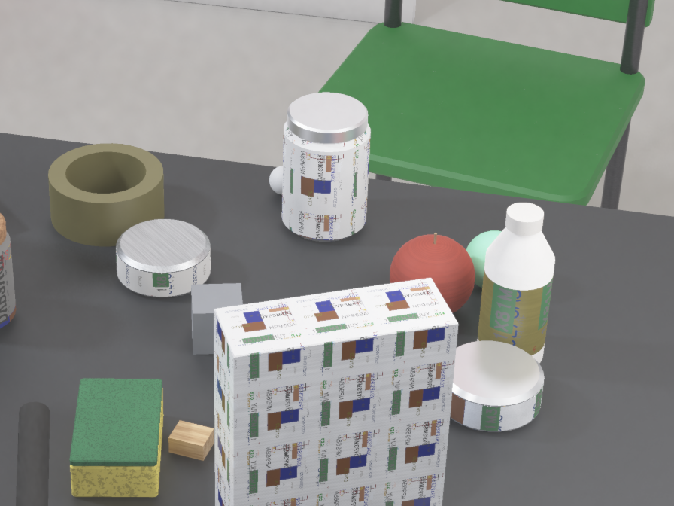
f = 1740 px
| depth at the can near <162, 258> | 1.54 metres. |
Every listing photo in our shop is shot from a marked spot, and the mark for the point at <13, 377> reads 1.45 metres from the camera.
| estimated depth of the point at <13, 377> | 1.45 metres. |
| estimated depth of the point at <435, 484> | 1.26 metres. |
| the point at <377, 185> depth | 1.72 metres. |
